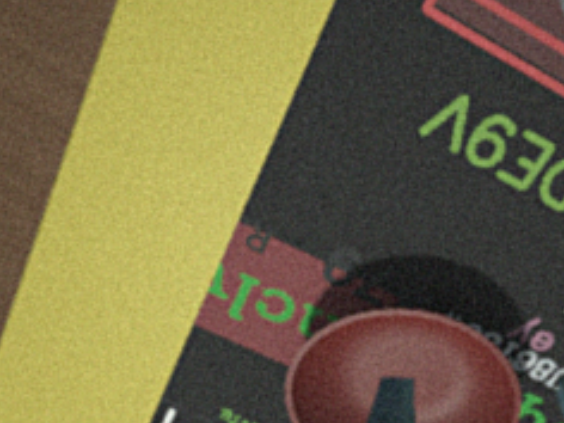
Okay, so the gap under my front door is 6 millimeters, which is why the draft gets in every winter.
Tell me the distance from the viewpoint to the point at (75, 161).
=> It's roughly 275 millimeters from the lens.
